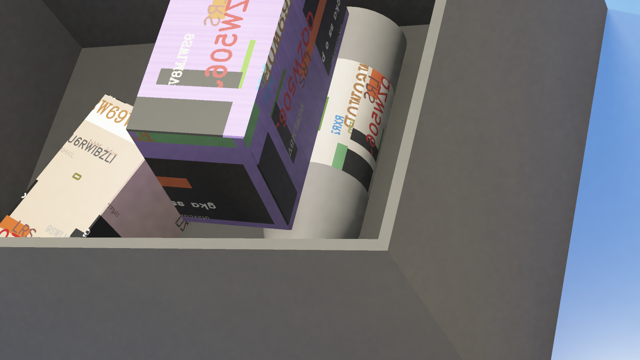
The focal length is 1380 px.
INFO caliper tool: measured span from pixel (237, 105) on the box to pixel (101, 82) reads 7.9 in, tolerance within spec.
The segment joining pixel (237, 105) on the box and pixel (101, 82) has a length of 7.9 in.
